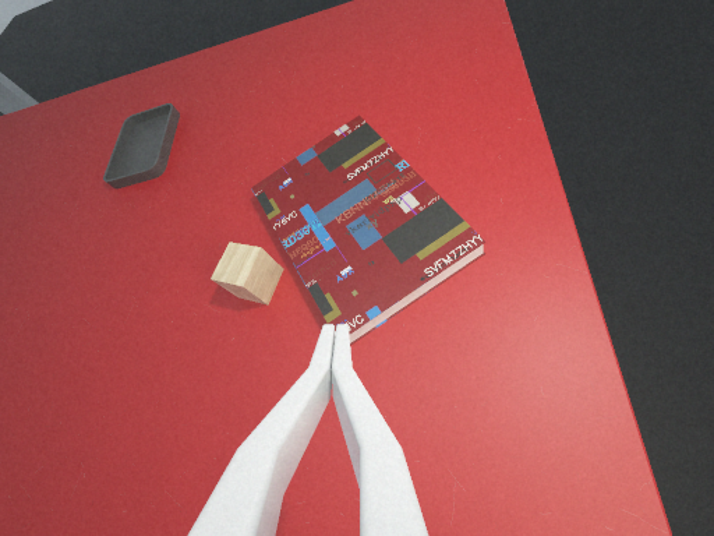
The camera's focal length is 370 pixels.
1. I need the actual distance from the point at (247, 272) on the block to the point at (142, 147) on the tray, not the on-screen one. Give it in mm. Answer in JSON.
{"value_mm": 414}
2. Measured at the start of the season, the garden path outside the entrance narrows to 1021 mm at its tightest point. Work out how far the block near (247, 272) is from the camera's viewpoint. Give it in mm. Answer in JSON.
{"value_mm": 374}
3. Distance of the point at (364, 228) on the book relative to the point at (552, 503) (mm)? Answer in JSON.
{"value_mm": 278}
